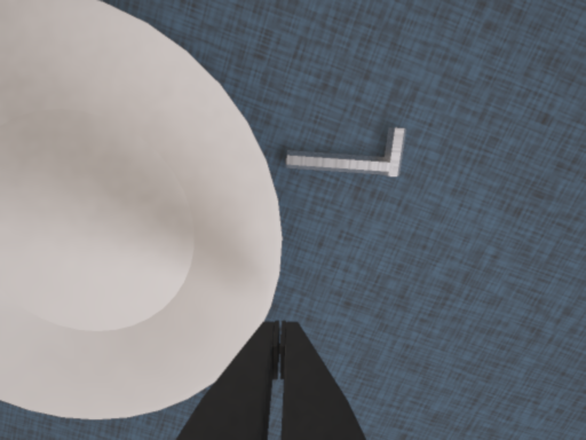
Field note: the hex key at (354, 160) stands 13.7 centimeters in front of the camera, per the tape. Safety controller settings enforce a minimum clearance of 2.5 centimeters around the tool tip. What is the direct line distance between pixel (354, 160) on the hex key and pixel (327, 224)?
2.9 centimeters
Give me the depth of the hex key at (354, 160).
13.7 centimeters
